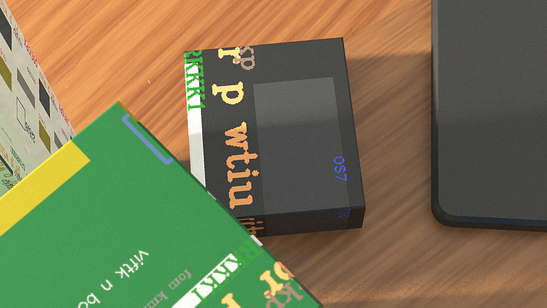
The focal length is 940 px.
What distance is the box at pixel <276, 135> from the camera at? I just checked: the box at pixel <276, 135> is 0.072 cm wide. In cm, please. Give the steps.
0.072 cm can't be right, so I'll go by the picture.
True size ~ 7.2 cm
Opposite edges: (189, 147), (355, 132)
Size in pixels = sqrt((355 - 189)**2 + (147 - 132)**2) = 167 px
Distance from the camera = focal length * true size / size in pixels = 940 * 7.2 / 167 = 40.5 cm
